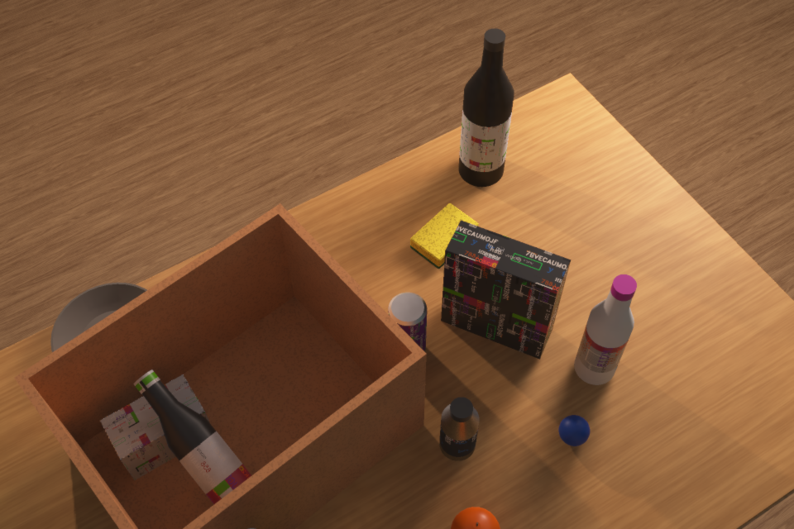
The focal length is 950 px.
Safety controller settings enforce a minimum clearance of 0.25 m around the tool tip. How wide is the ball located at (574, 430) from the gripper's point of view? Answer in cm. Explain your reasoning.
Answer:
Depth: about 130.5 cm
Endpoints: (563, 419), (585, 441)
Span in the image = sqrt((585 - 563)^2 + (441 - 419)^2) = 31 px
Real span = depth * span in the image / focal length = 130.5 * 31 / 950 = 4.3 cm
